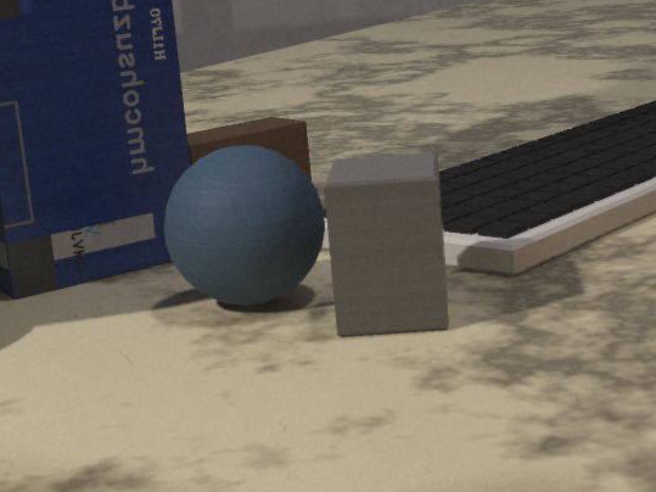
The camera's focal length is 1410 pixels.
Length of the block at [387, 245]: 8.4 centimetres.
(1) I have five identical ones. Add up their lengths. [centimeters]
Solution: 42 centimetres.
